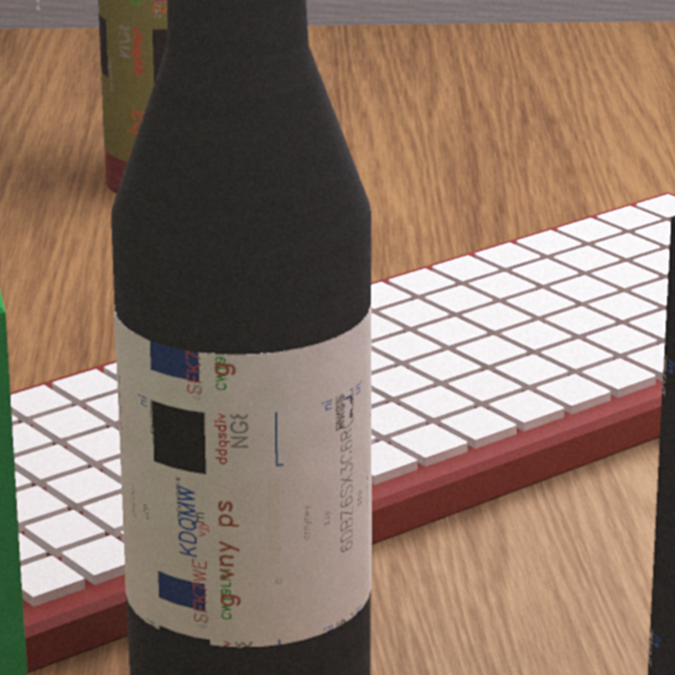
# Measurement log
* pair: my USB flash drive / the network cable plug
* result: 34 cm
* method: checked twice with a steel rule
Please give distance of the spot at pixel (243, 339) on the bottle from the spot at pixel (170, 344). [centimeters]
Approx. 1.7 cm.

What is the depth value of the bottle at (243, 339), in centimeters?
Approx. 58.7 cm.

